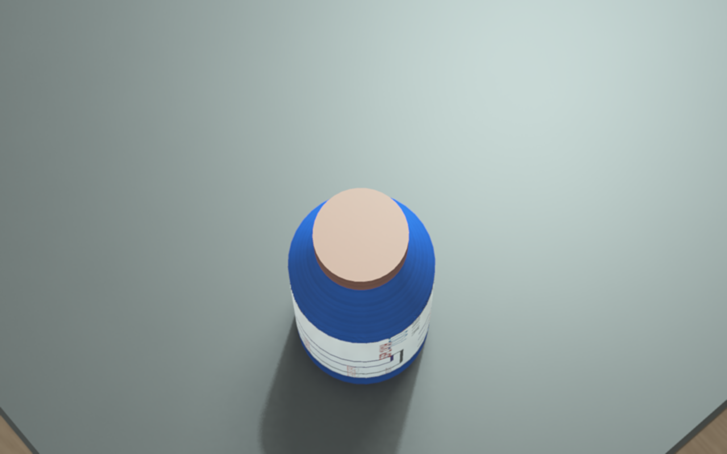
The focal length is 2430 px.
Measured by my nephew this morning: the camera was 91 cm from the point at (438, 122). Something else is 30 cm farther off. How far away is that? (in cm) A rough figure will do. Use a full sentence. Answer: It works out to 121 cm.
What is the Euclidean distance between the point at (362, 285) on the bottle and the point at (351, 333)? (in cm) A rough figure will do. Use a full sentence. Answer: The distance from the point at (362, 285) on the bottle to the point at (351, 333) is 4 cm.
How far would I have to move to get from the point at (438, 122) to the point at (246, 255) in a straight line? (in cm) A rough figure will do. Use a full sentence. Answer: From the point at (438, 122) to the point at (246, 255) it is 9 cm.
